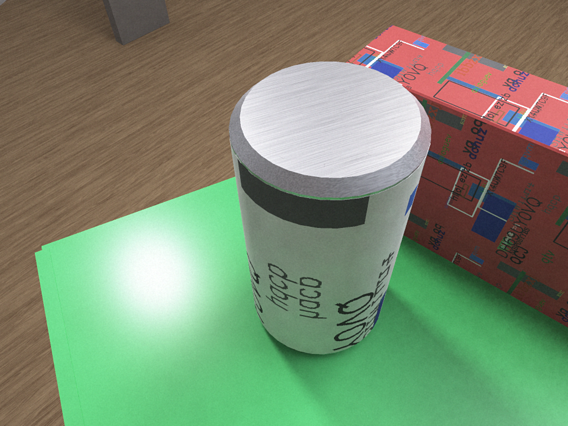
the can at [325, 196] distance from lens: 13cm
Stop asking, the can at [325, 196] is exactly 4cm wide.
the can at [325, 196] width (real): 4cm
